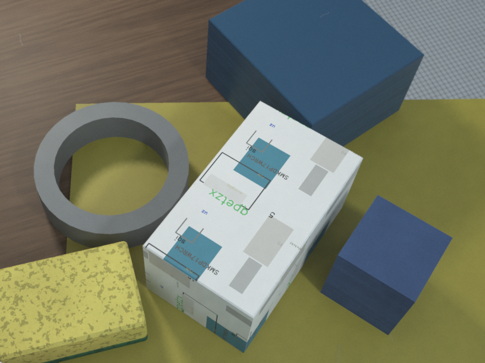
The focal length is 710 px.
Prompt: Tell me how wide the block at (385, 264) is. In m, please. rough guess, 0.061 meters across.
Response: 0.048

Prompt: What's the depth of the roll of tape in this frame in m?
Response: 0.497

